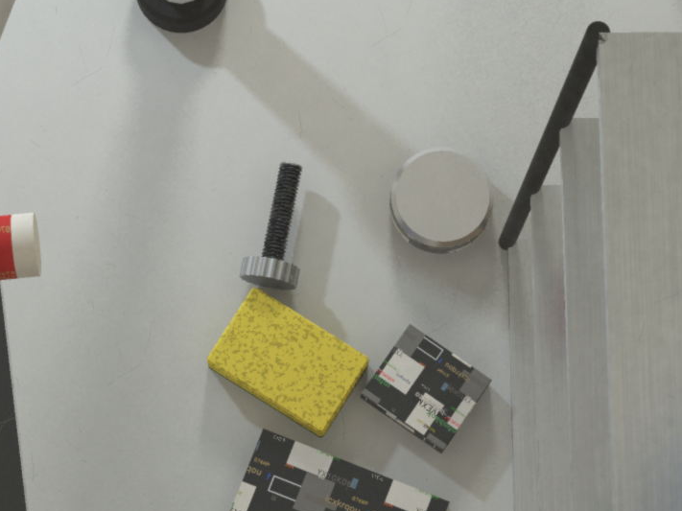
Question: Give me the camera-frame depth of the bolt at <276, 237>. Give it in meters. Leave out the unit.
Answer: 1.96

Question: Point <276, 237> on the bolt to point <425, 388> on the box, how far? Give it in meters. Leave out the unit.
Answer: 0.17

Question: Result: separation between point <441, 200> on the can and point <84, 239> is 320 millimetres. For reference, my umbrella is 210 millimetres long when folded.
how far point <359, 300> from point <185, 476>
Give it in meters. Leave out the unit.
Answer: 0.22

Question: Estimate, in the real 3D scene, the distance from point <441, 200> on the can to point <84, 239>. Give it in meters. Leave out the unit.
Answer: 0.32

